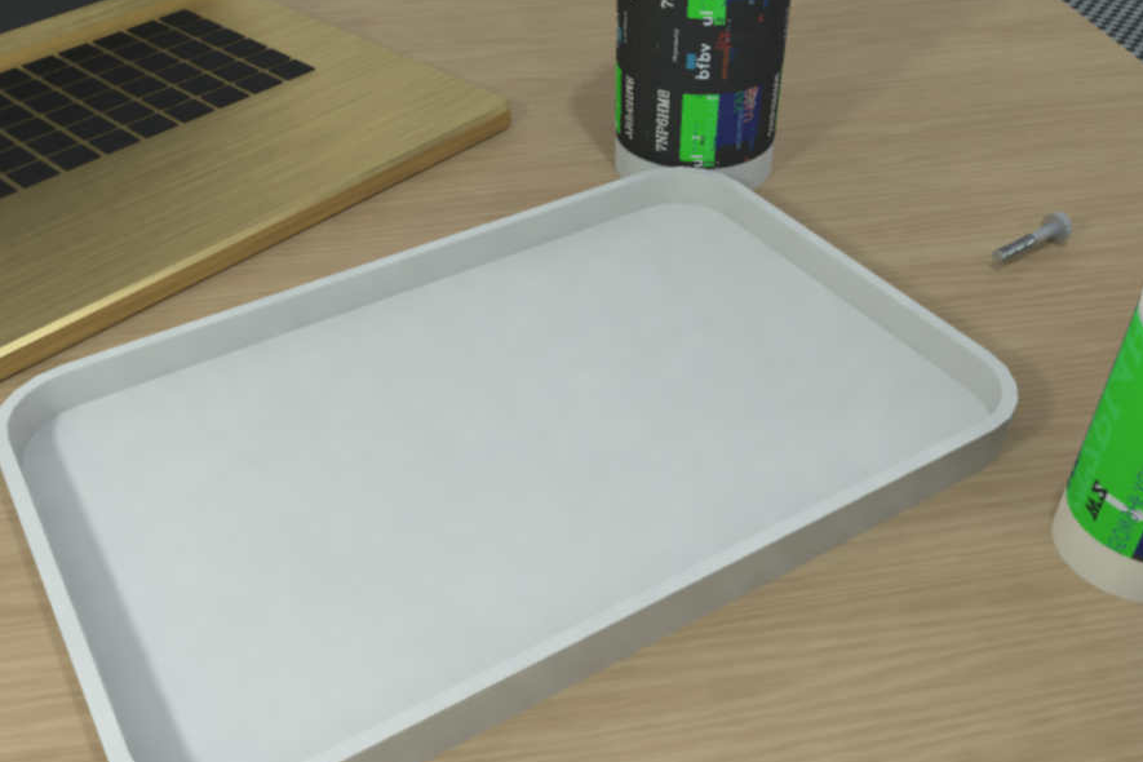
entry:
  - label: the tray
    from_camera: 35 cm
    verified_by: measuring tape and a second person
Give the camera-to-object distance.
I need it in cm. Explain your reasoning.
Depth ≈ 35.0 cm (given)
There's nothing to calculate: the depth is 35.0 cm.
